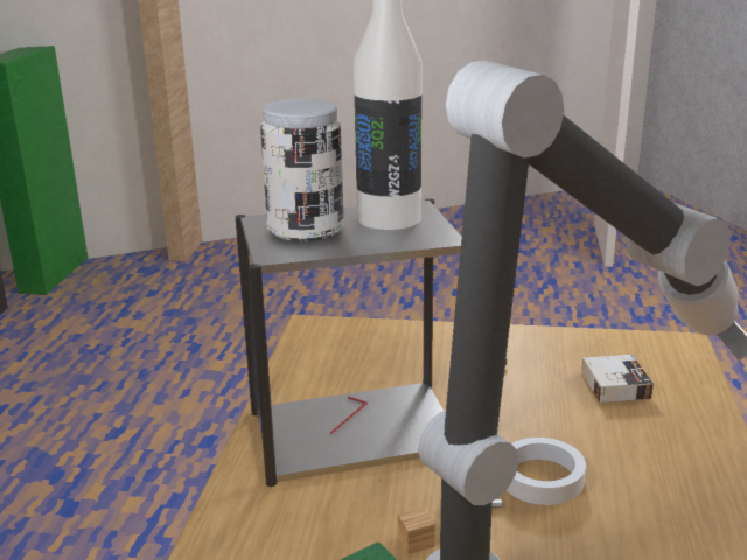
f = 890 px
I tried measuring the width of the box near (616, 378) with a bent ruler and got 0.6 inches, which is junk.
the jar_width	3.3 inches
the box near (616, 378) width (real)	3.3 inches
